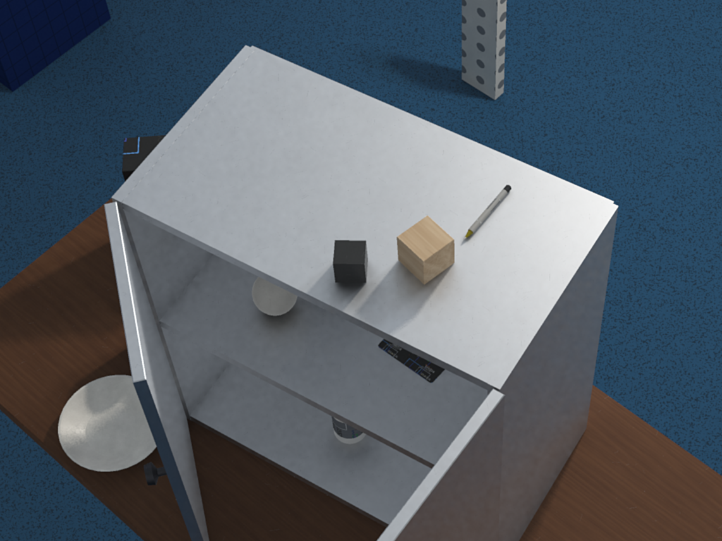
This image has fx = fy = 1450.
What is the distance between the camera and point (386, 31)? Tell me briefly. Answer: Roughly 3.7 metres.
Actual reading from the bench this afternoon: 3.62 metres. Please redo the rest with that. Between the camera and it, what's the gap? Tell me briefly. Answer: It's 3.62 metres away.
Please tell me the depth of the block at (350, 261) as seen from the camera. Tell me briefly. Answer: That's 1.48 metres.
